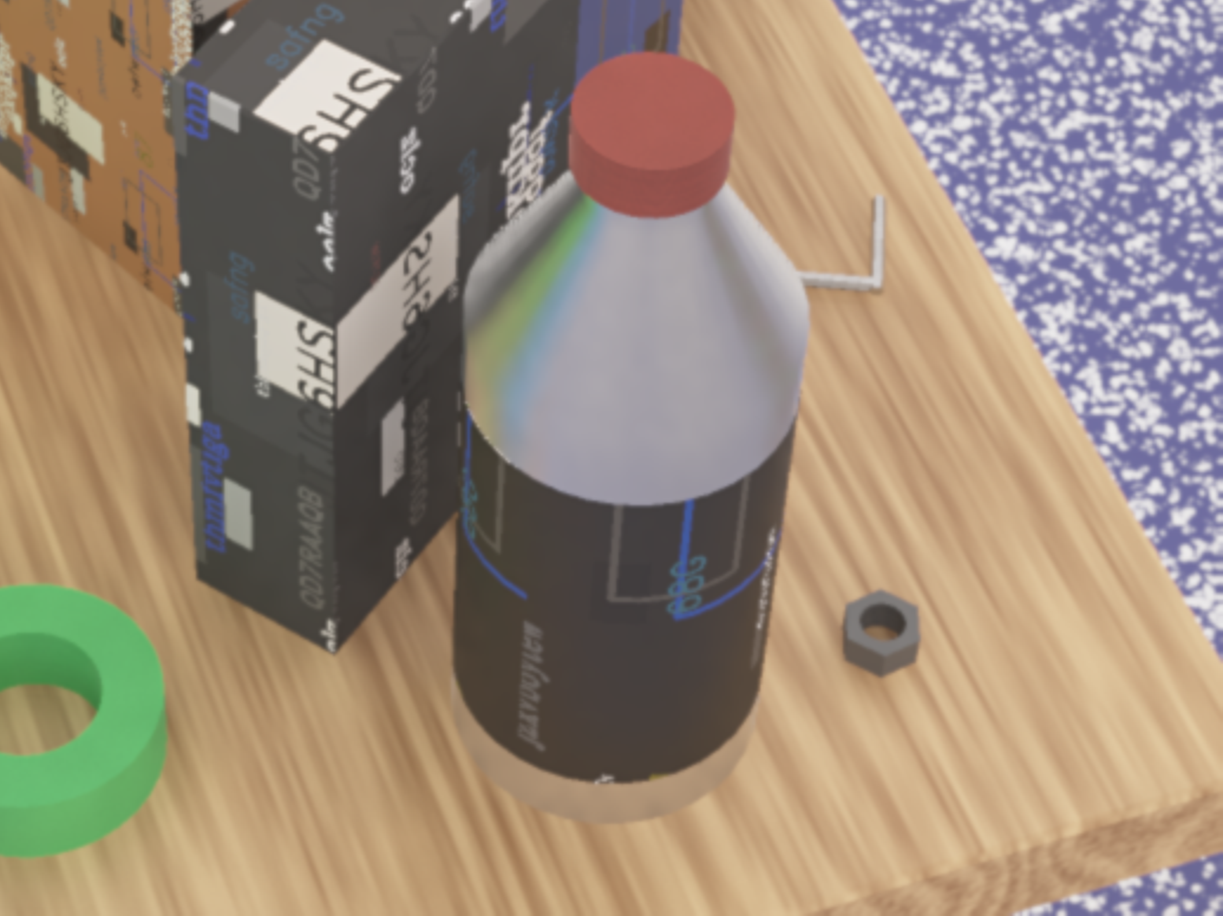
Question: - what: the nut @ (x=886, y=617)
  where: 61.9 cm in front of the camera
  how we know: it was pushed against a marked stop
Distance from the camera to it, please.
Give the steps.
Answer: Distance = 61.9 cm (as stated)
There's nothing to calculate: the depth is 61.9 cm.
